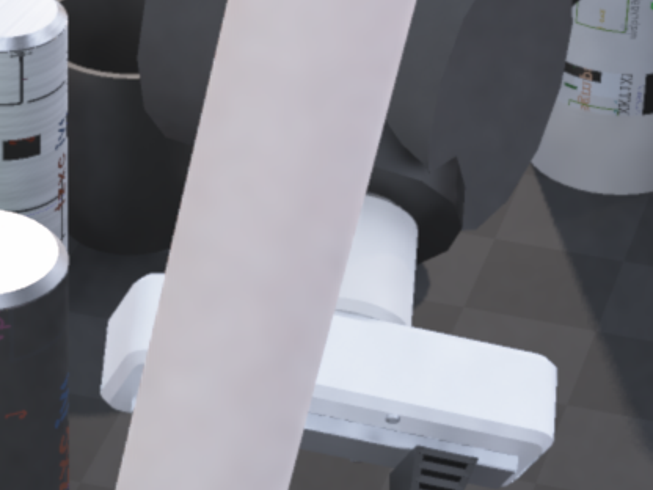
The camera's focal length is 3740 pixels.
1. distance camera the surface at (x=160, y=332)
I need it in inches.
approx. 38 in
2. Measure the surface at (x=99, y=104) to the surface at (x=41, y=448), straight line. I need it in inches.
approx. 8.1 in
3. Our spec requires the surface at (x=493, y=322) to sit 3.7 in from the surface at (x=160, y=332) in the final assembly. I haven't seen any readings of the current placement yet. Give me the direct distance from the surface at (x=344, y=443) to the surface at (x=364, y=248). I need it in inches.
approx. 2.5 in
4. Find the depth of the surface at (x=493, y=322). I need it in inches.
approx. 61.4 in
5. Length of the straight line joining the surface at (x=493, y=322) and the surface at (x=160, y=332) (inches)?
approx. 23.8 in
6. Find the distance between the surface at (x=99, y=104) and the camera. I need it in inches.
approx. 60.7 in
